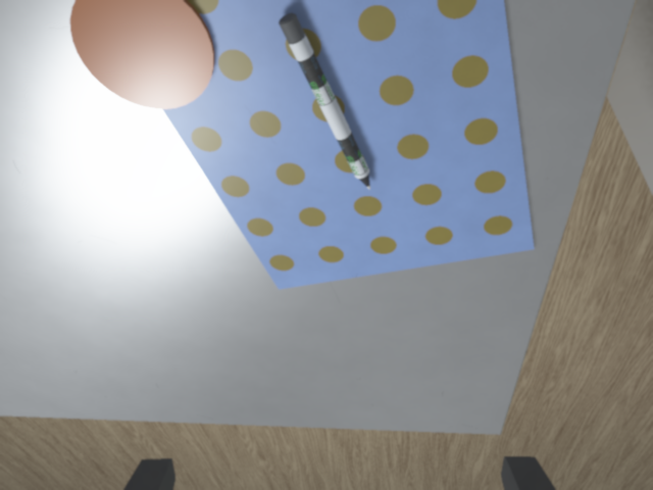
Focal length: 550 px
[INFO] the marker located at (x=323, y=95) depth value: 36 centimeters.
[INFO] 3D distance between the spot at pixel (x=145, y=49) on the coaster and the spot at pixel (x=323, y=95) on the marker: 12 centimeters.
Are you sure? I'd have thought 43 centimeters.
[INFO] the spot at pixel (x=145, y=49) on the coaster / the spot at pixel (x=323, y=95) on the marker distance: 12 centimeters.
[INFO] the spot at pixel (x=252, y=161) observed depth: 42 centimeters.
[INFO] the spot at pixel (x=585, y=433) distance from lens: 246 centimeters.
